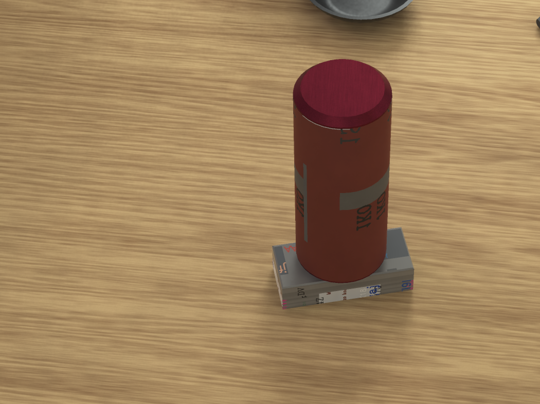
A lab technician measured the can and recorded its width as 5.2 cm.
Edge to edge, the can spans 5.2 cm.
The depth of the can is 92.9 cm.
